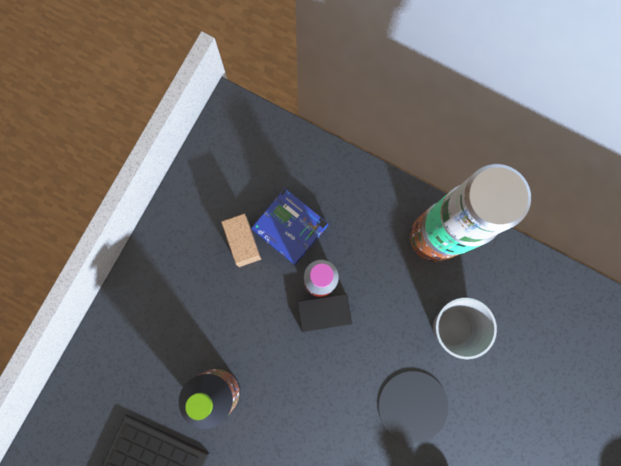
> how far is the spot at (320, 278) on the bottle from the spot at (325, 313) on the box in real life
Roughly 0.107 m.
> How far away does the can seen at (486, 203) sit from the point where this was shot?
Roughly 0.69 m.
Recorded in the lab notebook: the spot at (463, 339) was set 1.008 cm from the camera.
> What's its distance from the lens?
About 1.008 m, going by the photo. Is 1.008 cm a typo?
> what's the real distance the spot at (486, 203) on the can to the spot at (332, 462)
Roughly 0.484 m.
